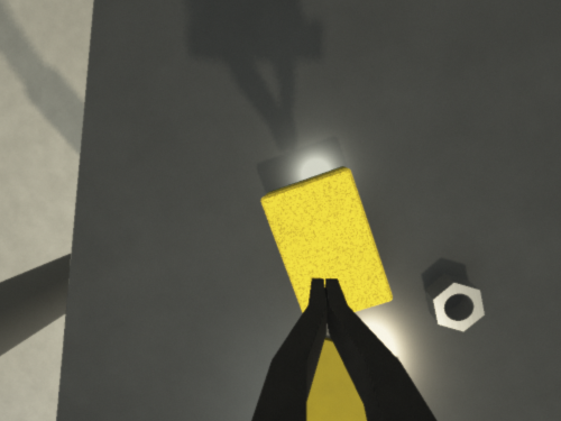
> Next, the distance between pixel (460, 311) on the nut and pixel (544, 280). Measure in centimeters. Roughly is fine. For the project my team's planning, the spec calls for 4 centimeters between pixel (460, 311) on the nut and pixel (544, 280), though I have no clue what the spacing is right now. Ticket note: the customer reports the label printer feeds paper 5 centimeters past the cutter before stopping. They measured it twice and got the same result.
around 8 centimeters
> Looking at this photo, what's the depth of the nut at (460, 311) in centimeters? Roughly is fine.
around 27 centimeters
